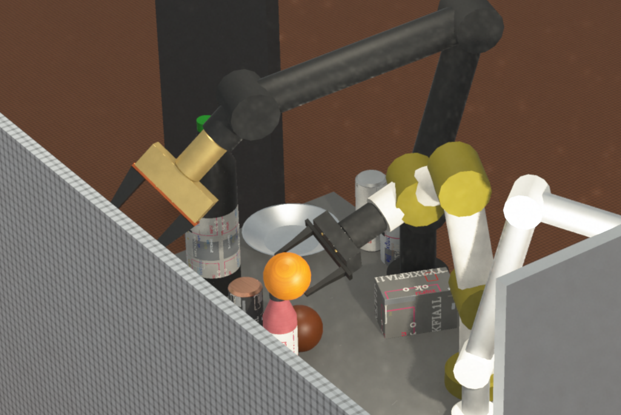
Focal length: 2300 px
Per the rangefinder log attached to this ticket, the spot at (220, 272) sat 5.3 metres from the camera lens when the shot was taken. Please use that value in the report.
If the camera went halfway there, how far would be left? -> 2.65 metres
